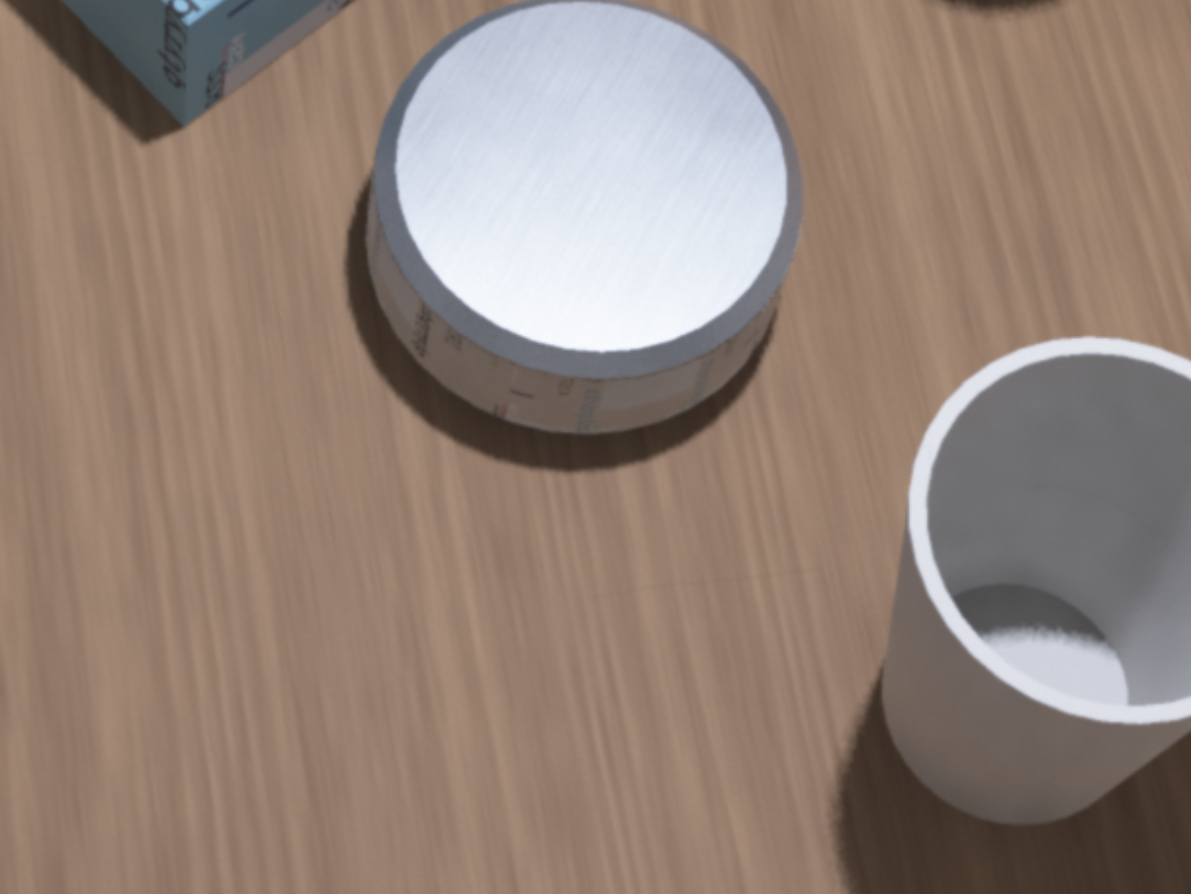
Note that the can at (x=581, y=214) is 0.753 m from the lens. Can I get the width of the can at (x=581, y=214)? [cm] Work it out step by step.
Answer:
Depth ~ 75.3 cm, as given
Opposite edges: (374, 163), (788, 266)
Span in pixels = sqrt((788 - 374)**2 + (266 - 163)**2) = 427 px
Focal length ~ 3860 px
Physical span = depth * span in pixels / focal length = 75.3 * 427 / 3860 = 8.3 cm
